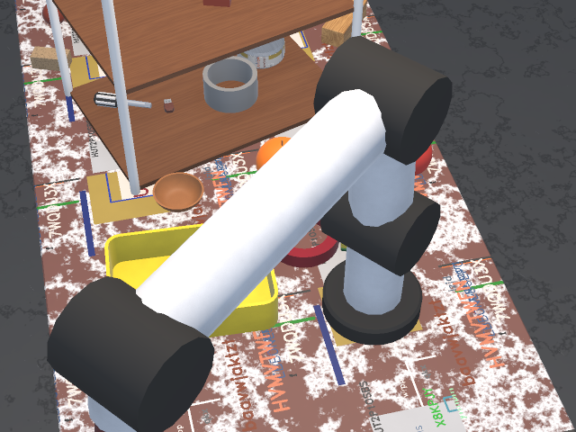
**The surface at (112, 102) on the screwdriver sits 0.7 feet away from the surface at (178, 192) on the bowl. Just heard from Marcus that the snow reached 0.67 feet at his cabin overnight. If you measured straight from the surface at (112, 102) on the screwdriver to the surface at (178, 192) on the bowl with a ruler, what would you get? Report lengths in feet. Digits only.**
0.7

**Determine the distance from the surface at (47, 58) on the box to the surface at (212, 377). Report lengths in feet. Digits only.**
2.2

